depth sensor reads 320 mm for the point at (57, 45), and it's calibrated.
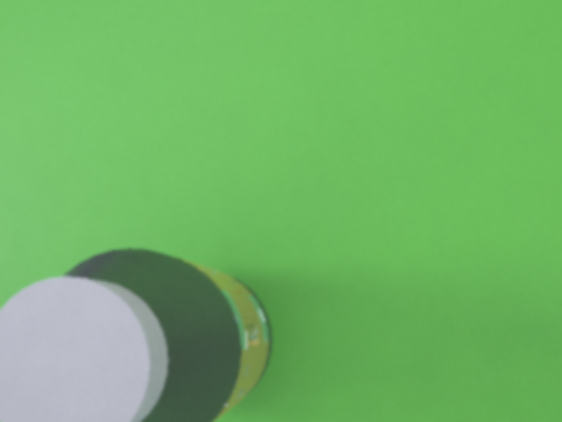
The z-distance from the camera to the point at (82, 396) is 147 mm.
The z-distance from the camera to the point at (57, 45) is 320 mm.
